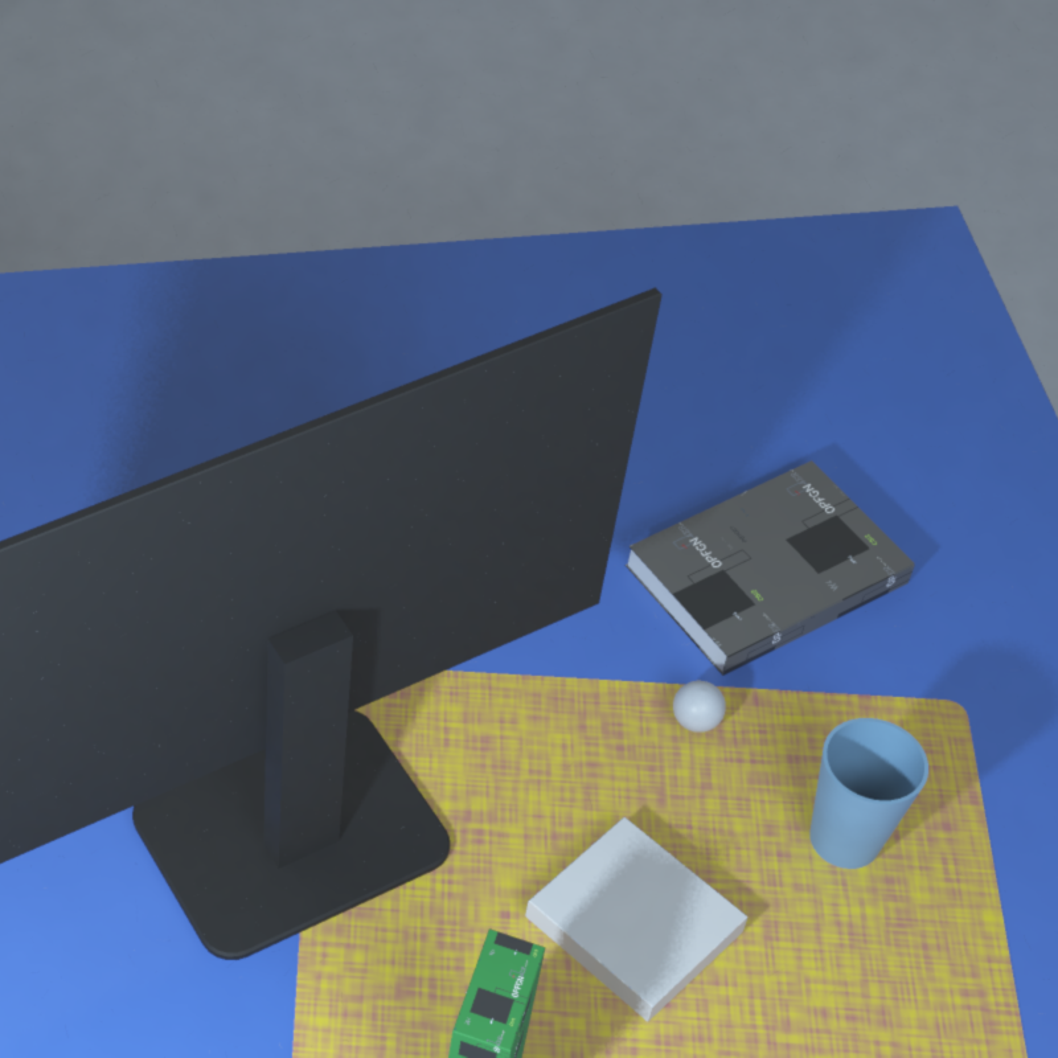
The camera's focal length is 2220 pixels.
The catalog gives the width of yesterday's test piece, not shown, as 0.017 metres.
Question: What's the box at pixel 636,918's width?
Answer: 0.13 metres

